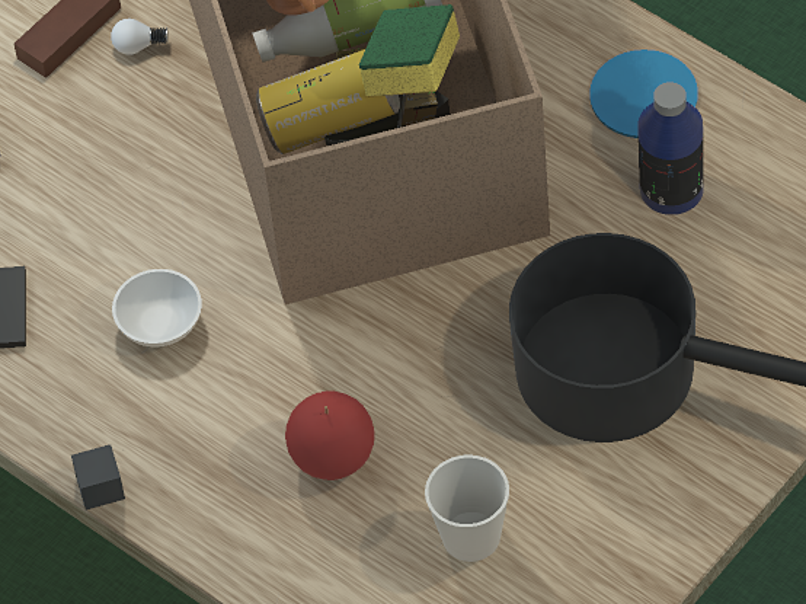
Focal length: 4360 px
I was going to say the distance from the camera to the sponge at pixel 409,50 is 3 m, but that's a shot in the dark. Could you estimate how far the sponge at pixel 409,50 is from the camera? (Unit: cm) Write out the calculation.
True size ≈ 8.7 cm
Opposite edges: (364, 54), (454, 47)
Size in the image = √((454 - 364)² + (54 - 47)²) = 90 px
Depth = focal length × true size / size in the image = 4360 × 8.7 / 90 = 421.5 cm
